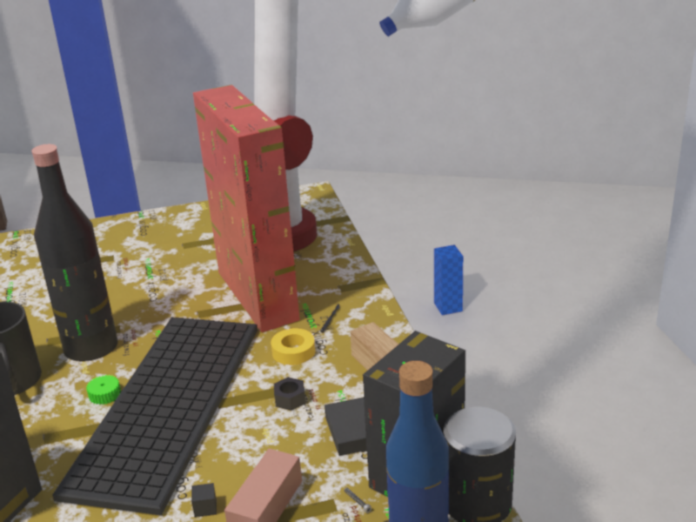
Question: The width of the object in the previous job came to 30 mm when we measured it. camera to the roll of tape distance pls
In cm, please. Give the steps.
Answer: True size ≈ 5.8 cm
Edges: (271, 347), (314, 347)
Size in the image = 314 - 271 = 43 px
Focal length ≈ 930 px
Distance from the camera = focal length * true size / size in the image = 930 * 5.8 / 43 = 125.4 cm
